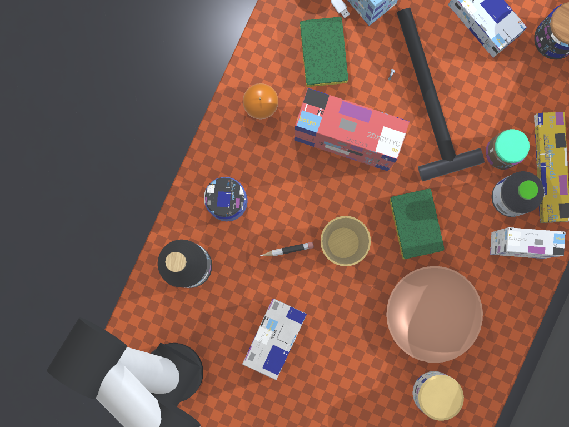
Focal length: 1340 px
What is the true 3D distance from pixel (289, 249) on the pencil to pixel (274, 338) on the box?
17 cm
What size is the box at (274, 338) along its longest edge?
12 cm
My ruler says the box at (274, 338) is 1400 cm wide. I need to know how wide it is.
It looks closer to 6 cm, so I'd double-check that 1400 cm.
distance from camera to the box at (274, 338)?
221 cm
